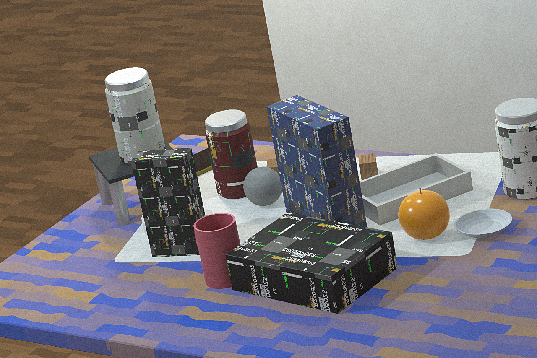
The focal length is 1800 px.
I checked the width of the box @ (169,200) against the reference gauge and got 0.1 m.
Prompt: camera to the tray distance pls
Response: 3.1 m.

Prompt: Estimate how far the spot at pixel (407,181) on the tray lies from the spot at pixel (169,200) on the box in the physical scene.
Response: 0.4 m.

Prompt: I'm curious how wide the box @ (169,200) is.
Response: 0.1 m.

